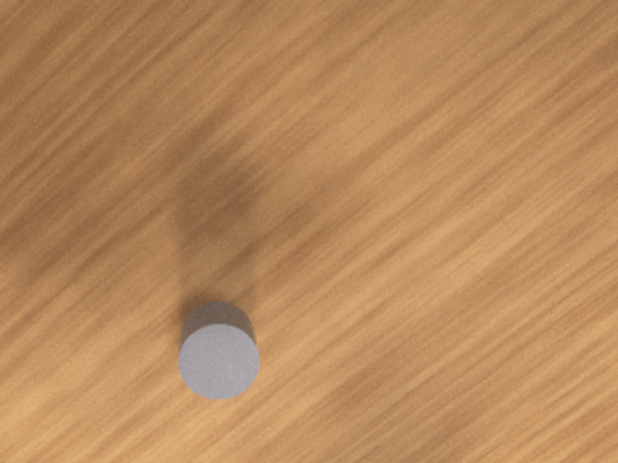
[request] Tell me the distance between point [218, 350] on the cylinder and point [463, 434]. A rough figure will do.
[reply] 13 centimeters
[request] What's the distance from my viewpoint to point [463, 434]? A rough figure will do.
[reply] 29 centimeters
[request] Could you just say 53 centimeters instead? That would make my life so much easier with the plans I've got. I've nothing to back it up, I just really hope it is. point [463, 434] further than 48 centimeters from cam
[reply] No
